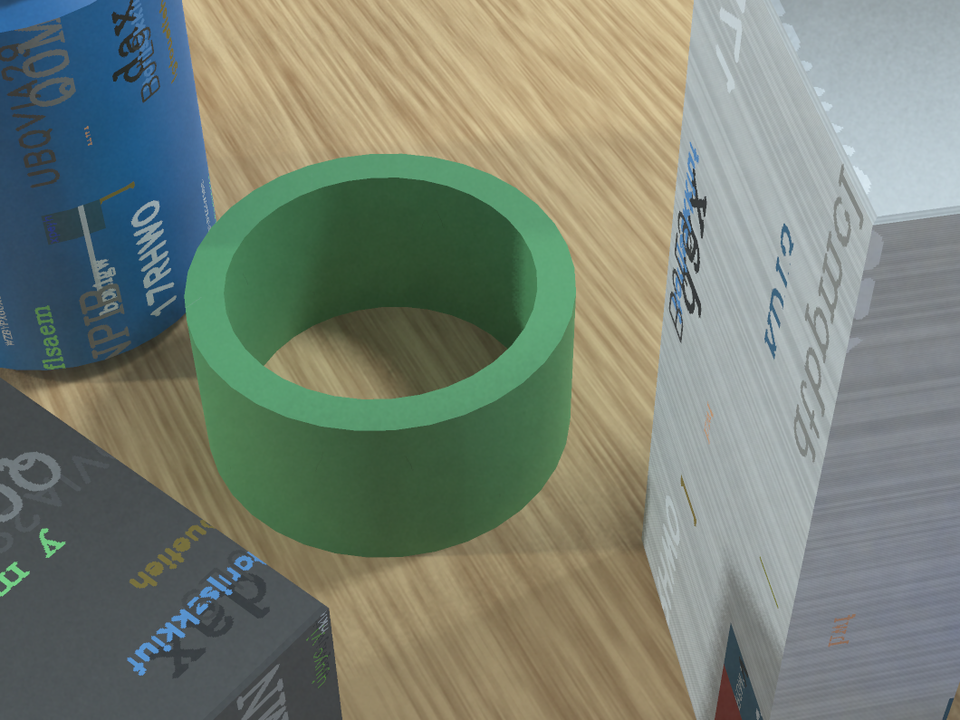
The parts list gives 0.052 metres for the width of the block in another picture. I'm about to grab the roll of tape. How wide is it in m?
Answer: around 0.09 metres
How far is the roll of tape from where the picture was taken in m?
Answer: around 0.479 metres
